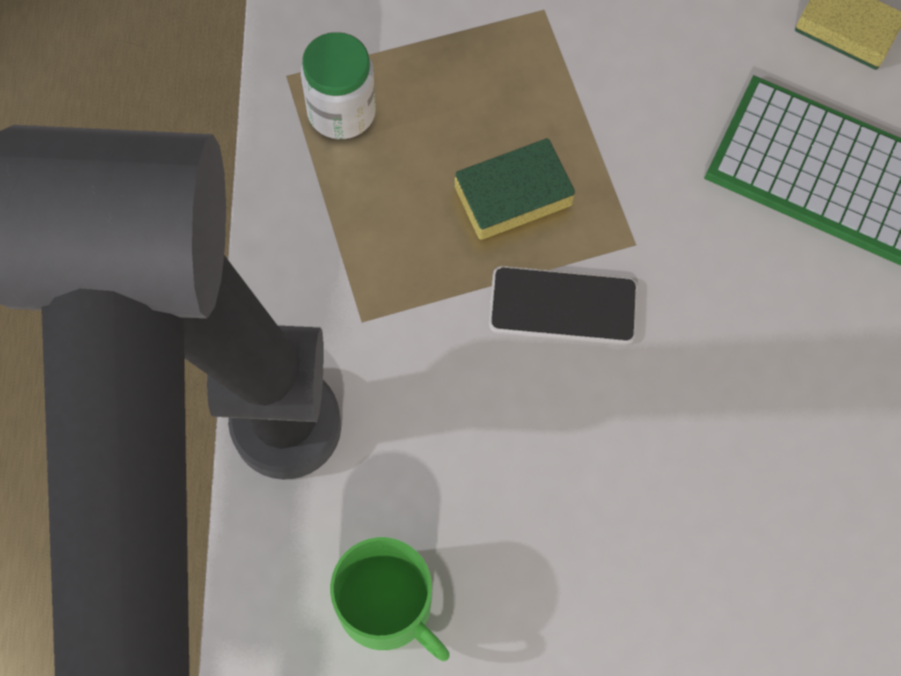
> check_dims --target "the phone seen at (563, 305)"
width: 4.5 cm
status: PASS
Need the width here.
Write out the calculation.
Physical size = 4.5 cm (as stated)
No estimate is needed, so the answer is 4.5 cm.
